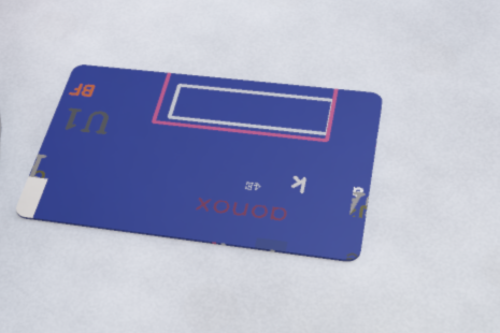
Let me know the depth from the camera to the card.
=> about 11.2 inches
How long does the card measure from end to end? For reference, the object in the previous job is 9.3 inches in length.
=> about 3.4 inches
